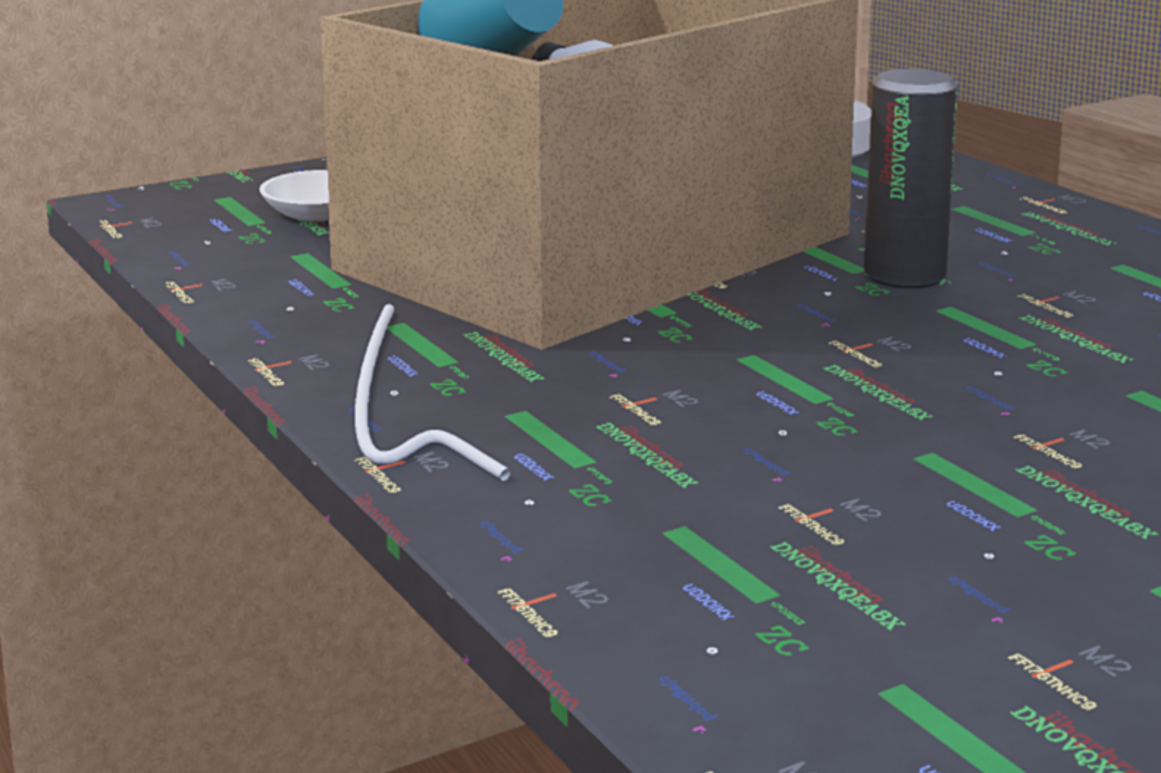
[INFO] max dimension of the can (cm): 14
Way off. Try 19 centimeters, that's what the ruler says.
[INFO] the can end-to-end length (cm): 19
